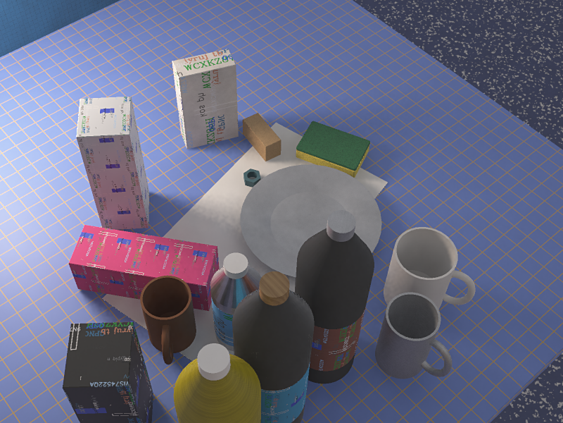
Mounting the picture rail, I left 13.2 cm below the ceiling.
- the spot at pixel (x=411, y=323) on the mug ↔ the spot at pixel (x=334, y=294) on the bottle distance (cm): 24.3
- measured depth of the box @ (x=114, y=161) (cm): 103.3
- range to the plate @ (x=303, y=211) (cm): 118.1
